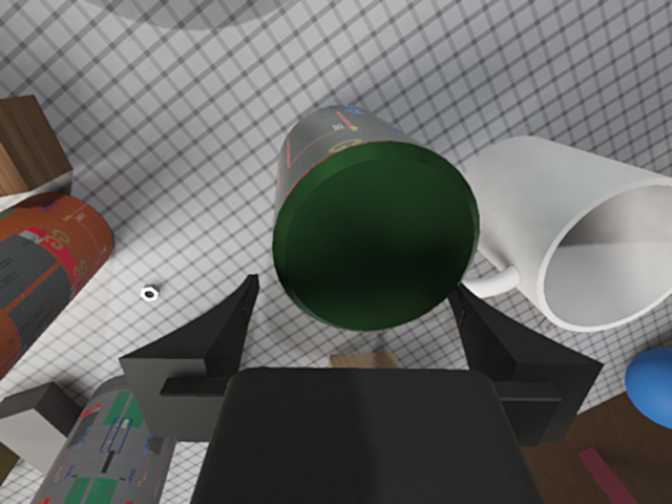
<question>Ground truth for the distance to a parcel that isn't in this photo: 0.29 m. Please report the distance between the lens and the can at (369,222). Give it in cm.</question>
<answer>~11.7 cm</answer>
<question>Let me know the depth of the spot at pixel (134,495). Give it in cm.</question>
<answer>~21.2 cm</answer>
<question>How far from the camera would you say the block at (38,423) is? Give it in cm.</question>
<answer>~25.4 cm</answer>
